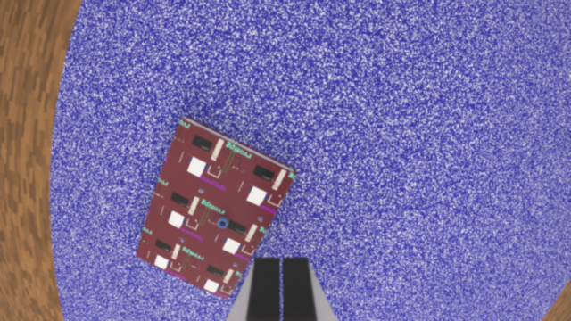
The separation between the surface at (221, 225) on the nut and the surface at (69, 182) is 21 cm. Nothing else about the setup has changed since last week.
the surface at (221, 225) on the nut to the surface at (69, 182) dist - 21 cm
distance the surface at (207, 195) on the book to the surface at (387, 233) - 20 cm
